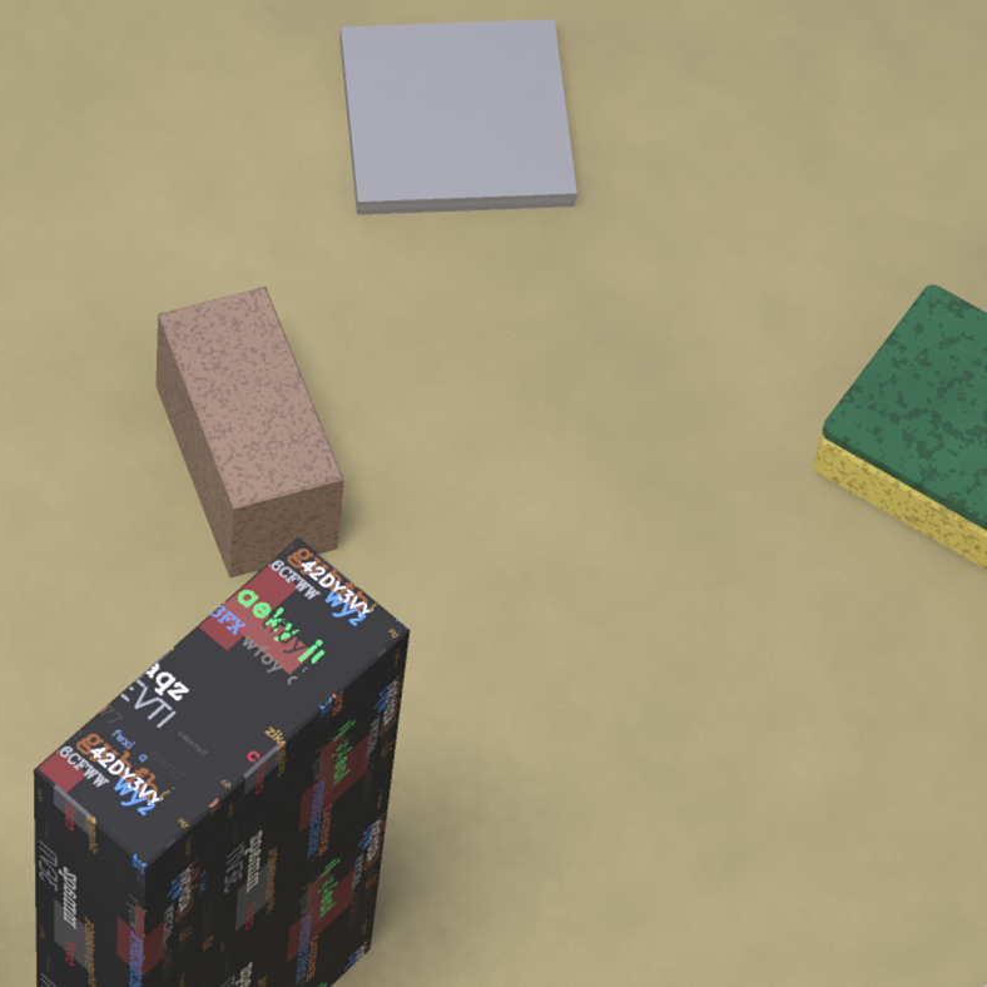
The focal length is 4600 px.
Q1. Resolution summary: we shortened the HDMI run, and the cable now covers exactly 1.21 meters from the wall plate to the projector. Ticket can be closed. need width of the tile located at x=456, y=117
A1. 0.07 meters.

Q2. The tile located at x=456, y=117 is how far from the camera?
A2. 1.44 meters.

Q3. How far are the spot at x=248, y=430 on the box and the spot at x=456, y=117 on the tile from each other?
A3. 0.16 meters.

